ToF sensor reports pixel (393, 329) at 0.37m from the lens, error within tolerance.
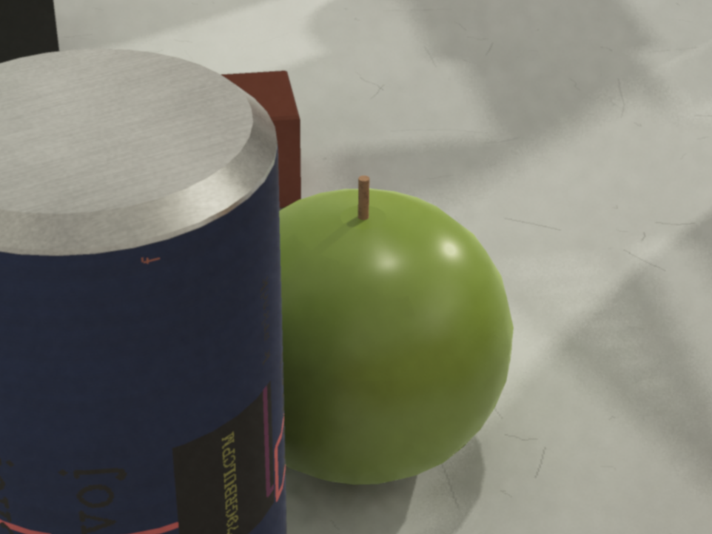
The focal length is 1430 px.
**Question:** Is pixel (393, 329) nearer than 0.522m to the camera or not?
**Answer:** yes

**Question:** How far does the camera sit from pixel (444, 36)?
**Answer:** The camera is 0.675m from pixel (444, 36).

